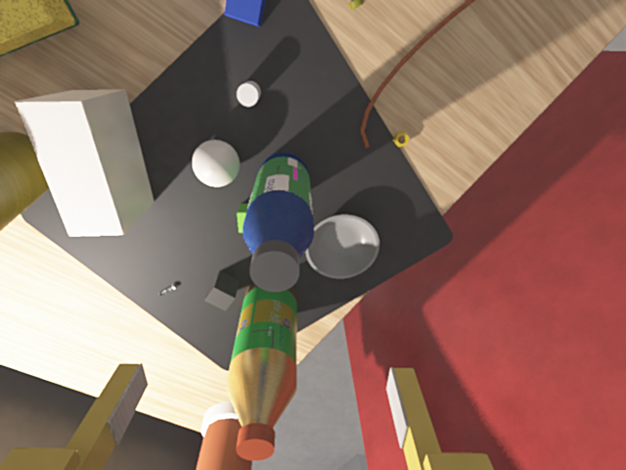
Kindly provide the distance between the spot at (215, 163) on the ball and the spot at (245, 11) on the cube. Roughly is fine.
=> Going straight from the spot at (215, 163) on the ball to the spot at (245, 11) on the cube covers 12 cm.
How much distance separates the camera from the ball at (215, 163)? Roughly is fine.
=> The ball at (215, 163) has a depth from the camera of 30 cm.
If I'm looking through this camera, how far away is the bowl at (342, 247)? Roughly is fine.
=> The bowl at (342, 247) sits 39 cm from the camera.
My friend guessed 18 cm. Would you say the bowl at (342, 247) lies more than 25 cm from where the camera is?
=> Yep
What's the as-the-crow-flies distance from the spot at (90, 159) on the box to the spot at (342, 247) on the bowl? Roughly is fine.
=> A straight line from the spot at (90, 159) on the box to the spot at (342, 247) on the bowl would be 25 cm long.
